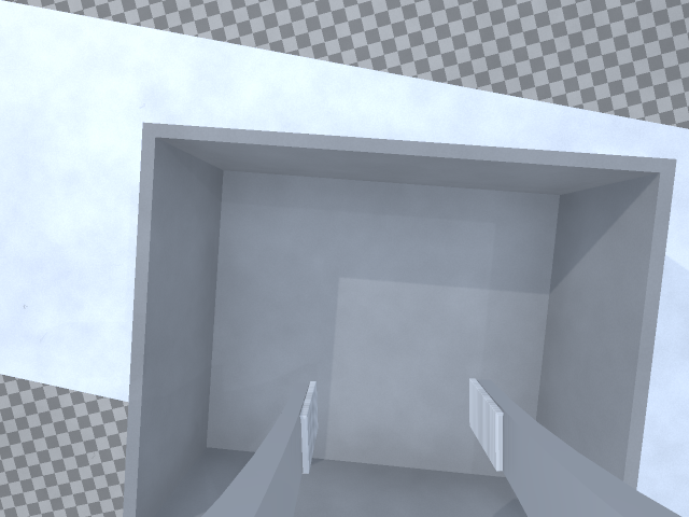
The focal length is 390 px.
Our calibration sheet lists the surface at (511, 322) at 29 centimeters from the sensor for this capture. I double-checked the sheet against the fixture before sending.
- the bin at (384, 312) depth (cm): 29
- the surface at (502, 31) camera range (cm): 28
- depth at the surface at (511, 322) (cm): 29
